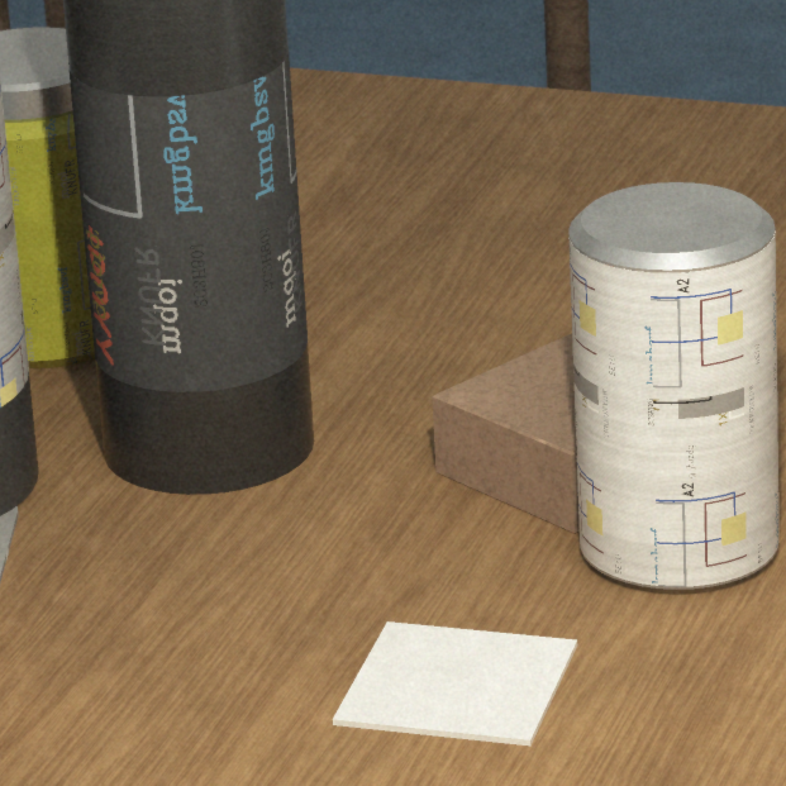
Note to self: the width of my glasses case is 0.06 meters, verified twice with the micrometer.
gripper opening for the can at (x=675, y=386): 0.06 meters
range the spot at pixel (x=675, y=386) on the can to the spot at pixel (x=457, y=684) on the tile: 0.12 meters
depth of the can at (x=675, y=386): 1.22 meters
